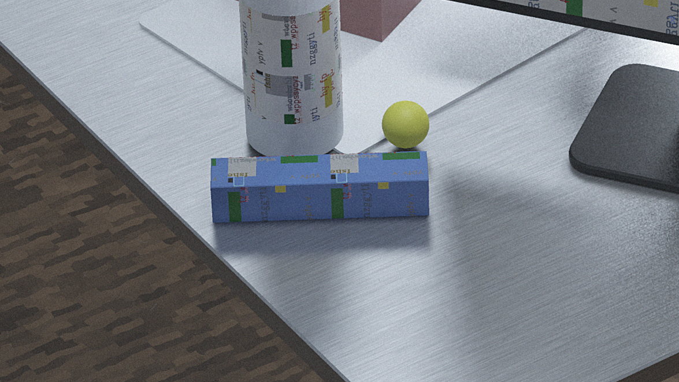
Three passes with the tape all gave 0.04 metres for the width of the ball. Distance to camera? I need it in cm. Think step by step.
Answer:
Real span = 4.0 cm (as stated)
Opposite edges: (382, 124), (429, 124)
Span in the image = 429 - 382 = 47 px
Focal length ≈ 3120 px
Distance from the camera = focal length × real span / span in the image = 3120 × 4.0 / 47 = 265.5 cm
